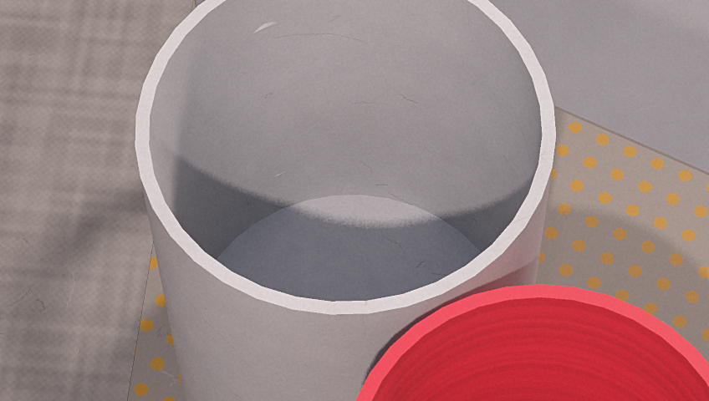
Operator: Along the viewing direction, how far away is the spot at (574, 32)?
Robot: 1453 millimetres
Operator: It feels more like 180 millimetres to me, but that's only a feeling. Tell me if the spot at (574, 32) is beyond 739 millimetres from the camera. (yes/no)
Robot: yes
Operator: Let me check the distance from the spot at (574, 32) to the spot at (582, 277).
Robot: 901 millimetres
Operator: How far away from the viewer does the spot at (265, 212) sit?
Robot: 570 millimetres
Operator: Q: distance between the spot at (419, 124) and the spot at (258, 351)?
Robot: 96 millimetres
